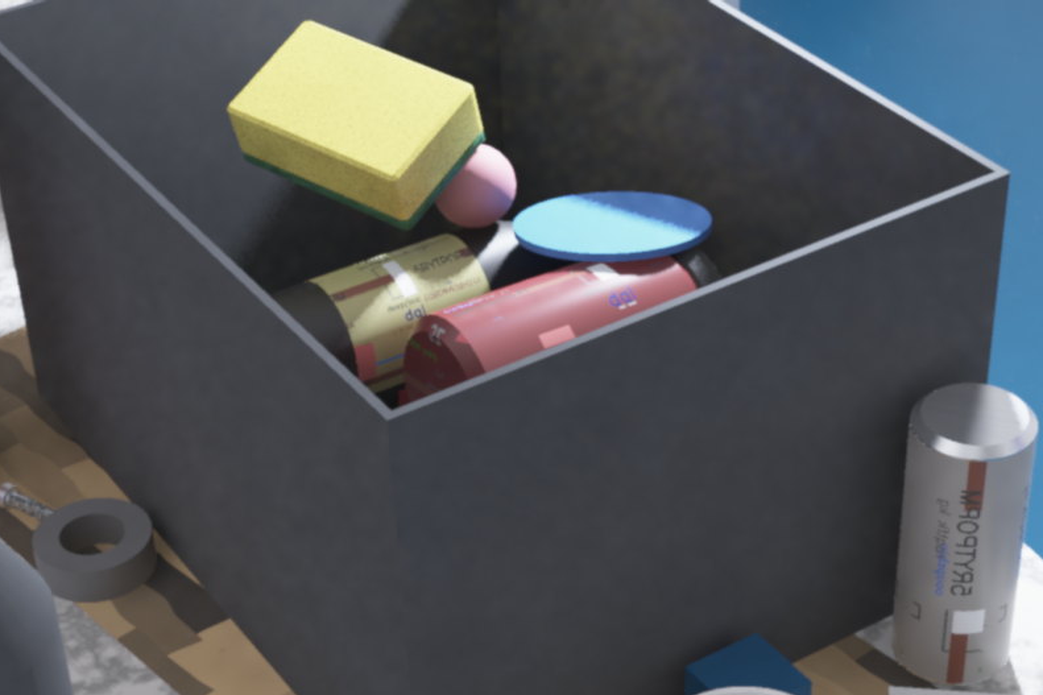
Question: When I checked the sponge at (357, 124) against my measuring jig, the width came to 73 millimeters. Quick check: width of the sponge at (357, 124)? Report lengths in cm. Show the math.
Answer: Actual size ≈ 7.3 cm (from the question)
So the width is 7.3 cm.
